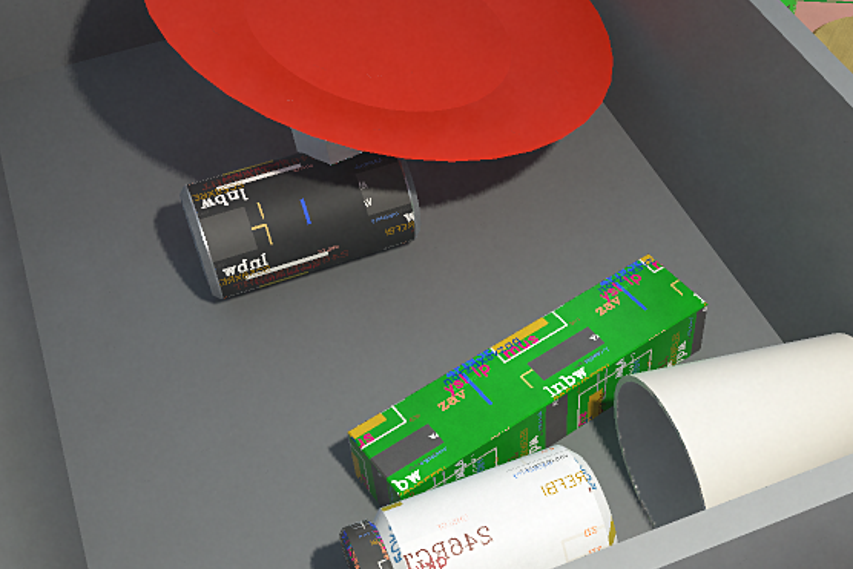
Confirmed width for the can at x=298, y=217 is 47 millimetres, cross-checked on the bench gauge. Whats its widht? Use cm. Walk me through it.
Actual span ≈ 4.7 cm (as stated)
There's nothing to calculate: the width is 4.7 cm.
